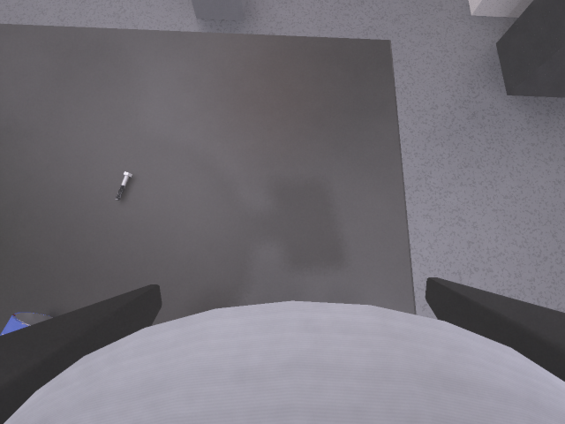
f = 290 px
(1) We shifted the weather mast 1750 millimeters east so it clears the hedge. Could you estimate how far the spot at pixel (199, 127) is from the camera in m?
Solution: 0.204 meters
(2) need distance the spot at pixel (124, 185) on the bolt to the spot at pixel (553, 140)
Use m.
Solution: 1.579 meters
